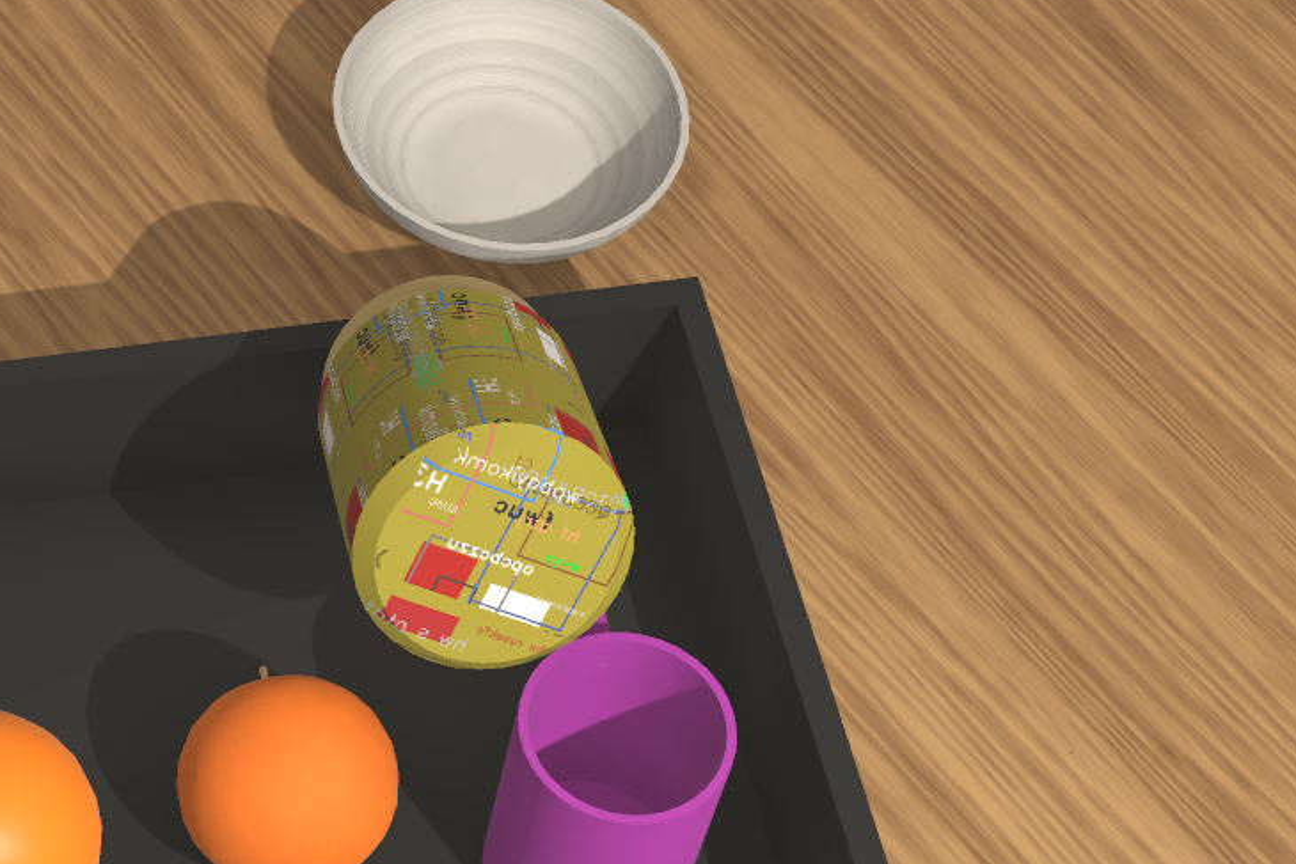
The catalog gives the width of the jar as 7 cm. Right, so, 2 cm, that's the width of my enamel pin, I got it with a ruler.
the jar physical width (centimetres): 7
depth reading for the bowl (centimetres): 102
